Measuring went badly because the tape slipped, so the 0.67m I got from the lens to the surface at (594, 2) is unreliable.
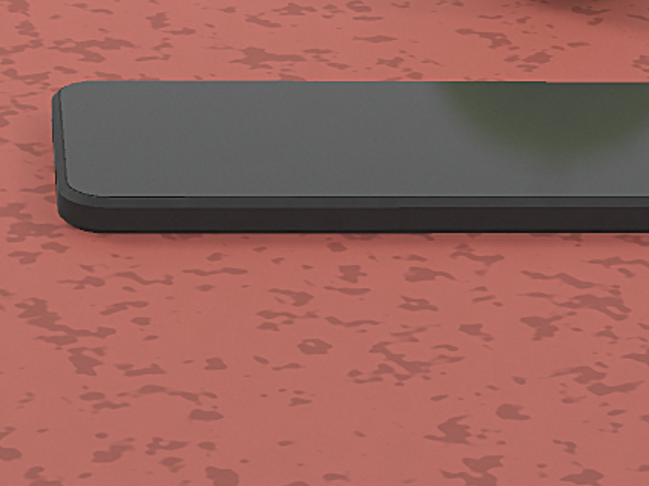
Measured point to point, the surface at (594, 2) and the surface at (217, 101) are 0.143m apart.
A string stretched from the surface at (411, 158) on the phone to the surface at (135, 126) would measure 0.062m.
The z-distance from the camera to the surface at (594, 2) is 0.874m.
